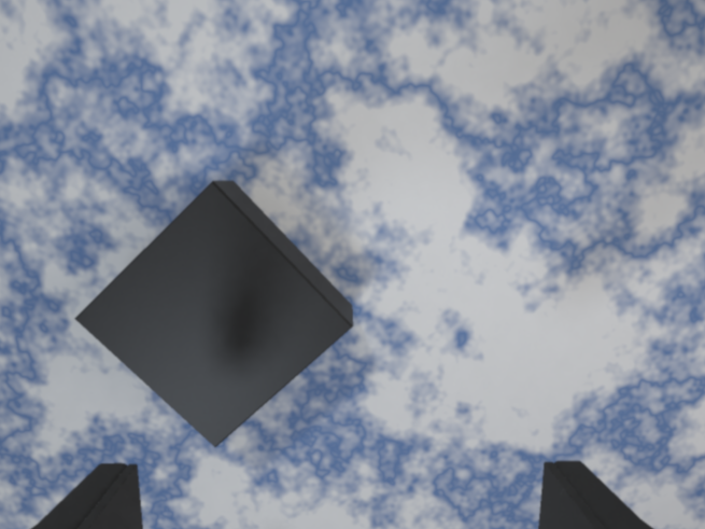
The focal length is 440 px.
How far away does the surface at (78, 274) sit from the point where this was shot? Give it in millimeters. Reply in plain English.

The surface at (78, 274) is at a depth of 183 mm.

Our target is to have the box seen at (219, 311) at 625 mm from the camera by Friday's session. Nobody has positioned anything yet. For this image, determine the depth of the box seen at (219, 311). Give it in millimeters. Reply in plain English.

The distance from the camera to the box seen at (219, 311) is 157 mm.

